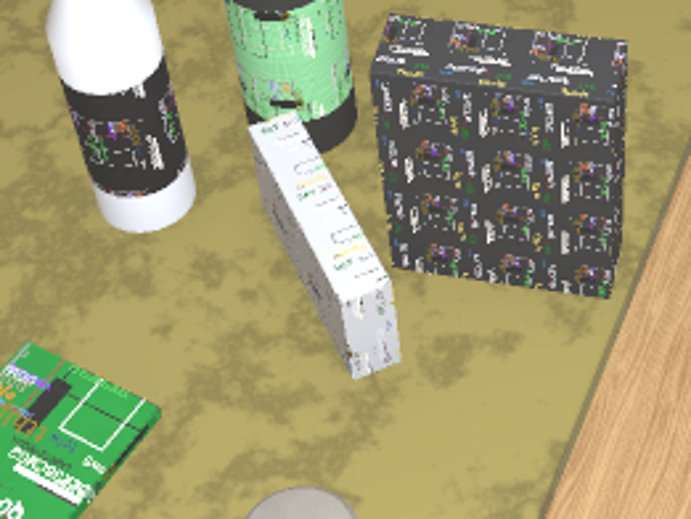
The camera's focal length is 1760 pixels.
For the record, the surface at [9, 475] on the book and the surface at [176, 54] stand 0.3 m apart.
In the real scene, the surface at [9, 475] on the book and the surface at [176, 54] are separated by 0.3 m, point to point.
